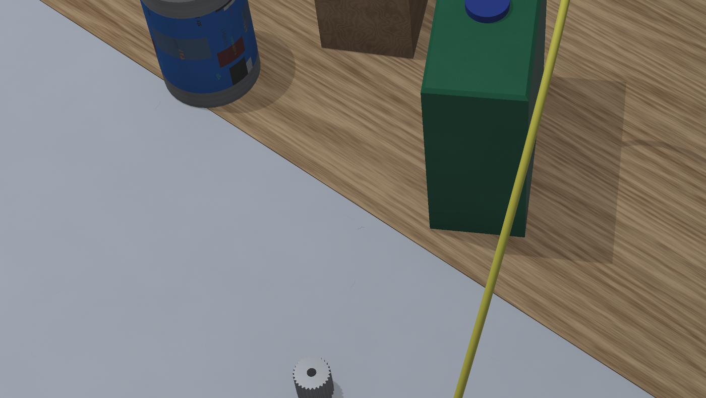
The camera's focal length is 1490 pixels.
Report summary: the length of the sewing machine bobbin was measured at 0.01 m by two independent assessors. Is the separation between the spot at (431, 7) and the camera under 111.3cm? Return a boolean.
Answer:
true
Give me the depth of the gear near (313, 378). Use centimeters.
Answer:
79.9cm
